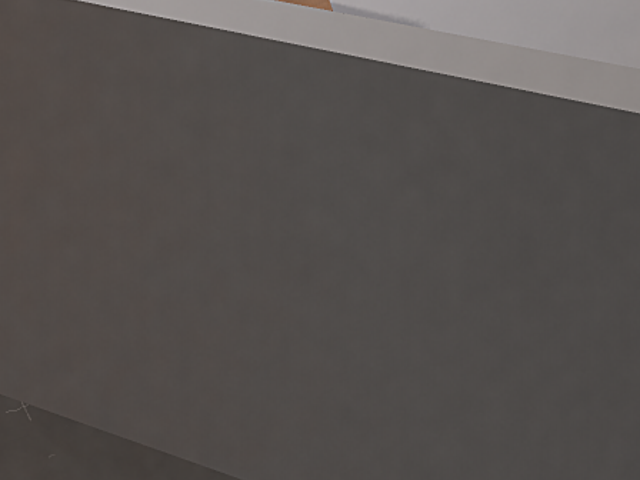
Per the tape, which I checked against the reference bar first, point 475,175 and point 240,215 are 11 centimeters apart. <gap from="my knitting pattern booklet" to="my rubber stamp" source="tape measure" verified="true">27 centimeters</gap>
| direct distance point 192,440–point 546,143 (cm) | 28 |
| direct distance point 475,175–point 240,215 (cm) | 11 |
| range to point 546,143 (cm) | 60 |
